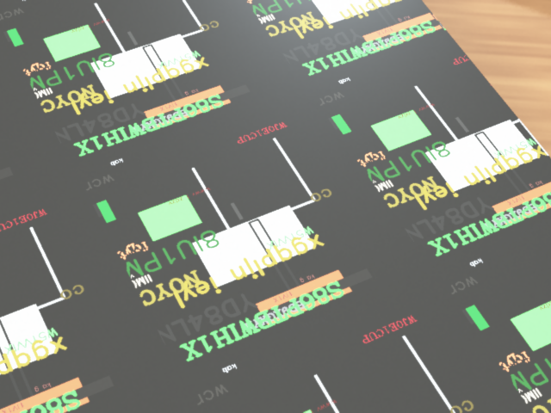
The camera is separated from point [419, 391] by 9.8 inches.
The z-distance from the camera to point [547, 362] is 10 inches.
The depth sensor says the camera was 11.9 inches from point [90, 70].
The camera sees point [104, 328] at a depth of 10.1 inches.
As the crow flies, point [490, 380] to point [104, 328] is 3.3 inches.
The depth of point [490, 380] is 9.9 inches.
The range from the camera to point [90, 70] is 11.9 inches.
